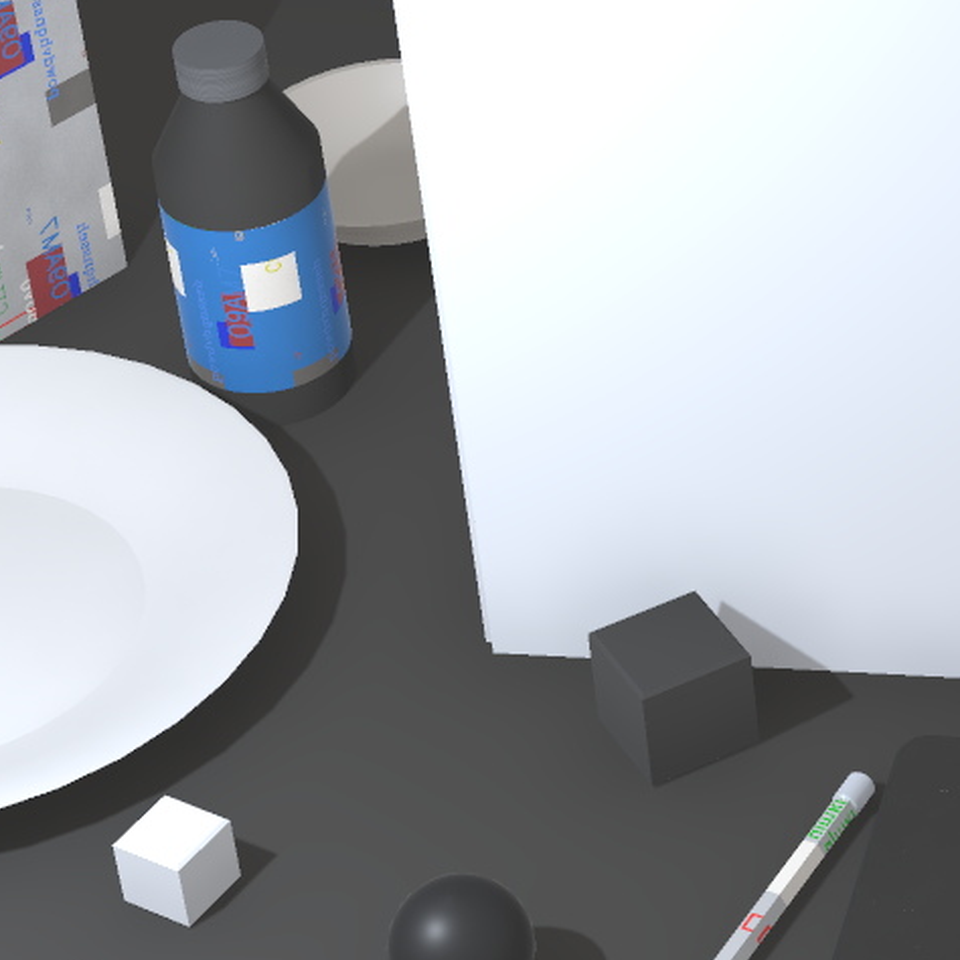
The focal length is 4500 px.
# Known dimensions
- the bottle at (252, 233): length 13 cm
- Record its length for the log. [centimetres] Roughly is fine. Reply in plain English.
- Based on your figure, 13 cm.
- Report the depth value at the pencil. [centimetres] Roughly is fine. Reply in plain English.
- That's 119 cm.
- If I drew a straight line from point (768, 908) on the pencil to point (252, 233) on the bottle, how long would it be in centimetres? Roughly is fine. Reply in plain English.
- It comes to 29 cm.
